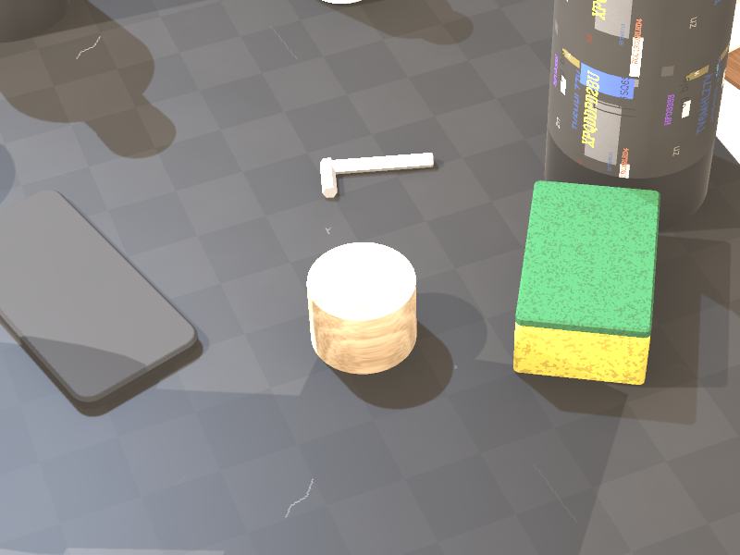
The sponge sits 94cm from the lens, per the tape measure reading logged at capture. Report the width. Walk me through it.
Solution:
Distance ~ 94.0 cm, as given
Opposite edges: (521, 274), (653, 288)
Size in pixels = sqrt((653 - 521)**2 + (288 - 274)**2) = 133 px
Focal length ~ 1700 px
Real size = distance * size in pixels / focal length = 94.0 * 133 / 1700 = 7.4 cm
